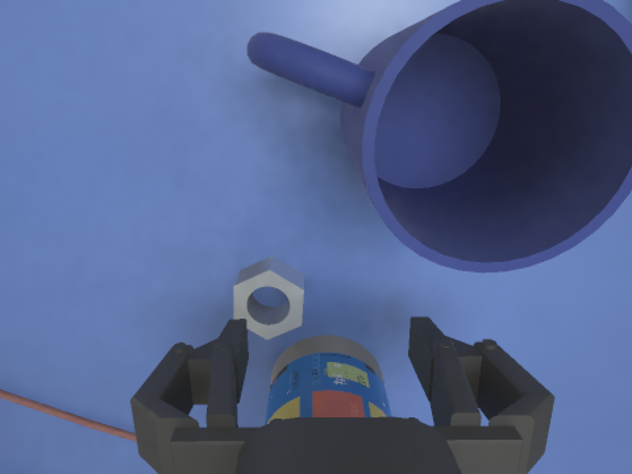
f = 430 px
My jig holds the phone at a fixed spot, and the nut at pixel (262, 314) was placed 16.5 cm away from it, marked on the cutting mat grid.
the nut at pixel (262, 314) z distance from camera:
16.5 cm
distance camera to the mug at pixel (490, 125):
14.5 cm
